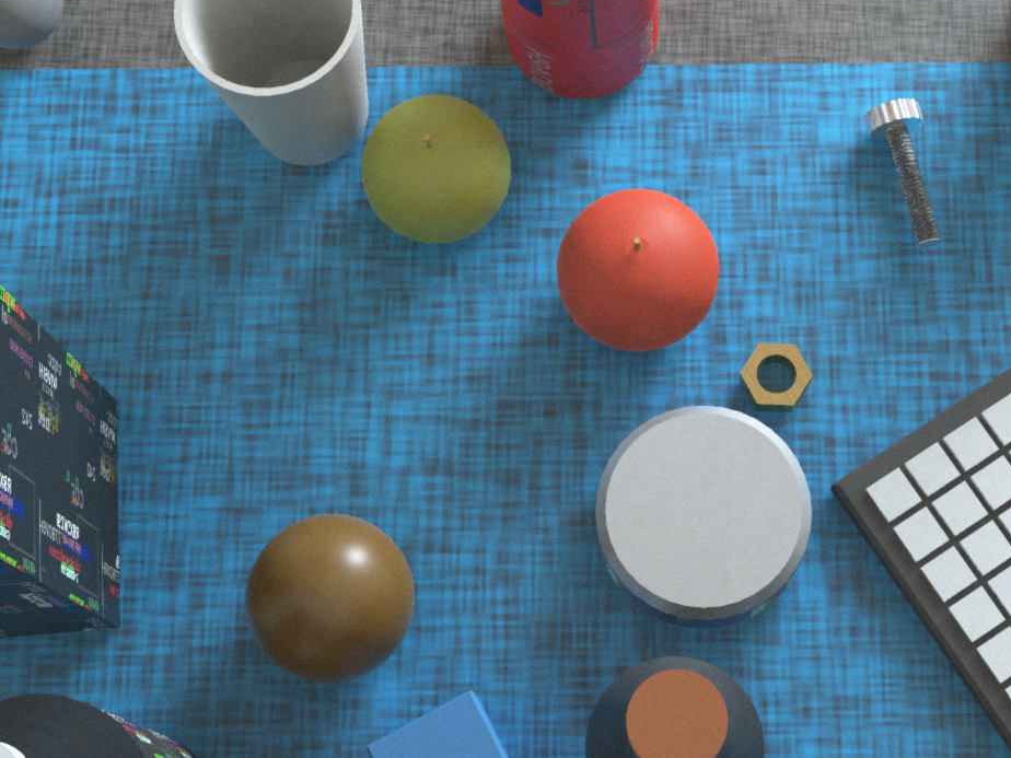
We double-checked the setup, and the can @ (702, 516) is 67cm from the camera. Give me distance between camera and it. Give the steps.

Depth: about 67.0 cm (from the question)
There's nothing to calculate: the depth is 67.0 cm.
